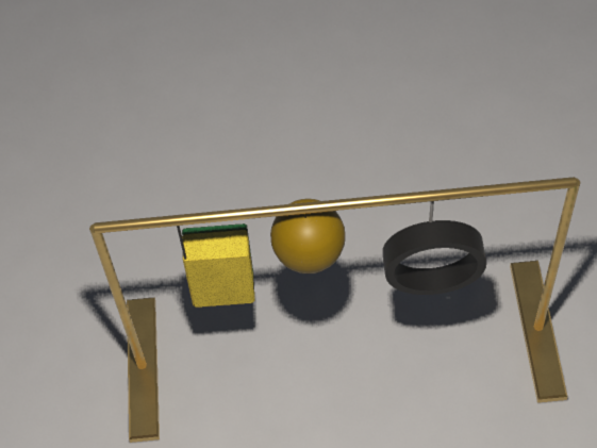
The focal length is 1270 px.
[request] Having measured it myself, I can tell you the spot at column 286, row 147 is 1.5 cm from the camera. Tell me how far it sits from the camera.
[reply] That 1.5 cm doesn't fit this picture. I'd estimate 1.463 m.
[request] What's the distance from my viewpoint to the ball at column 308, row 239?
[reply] ~1.092 m
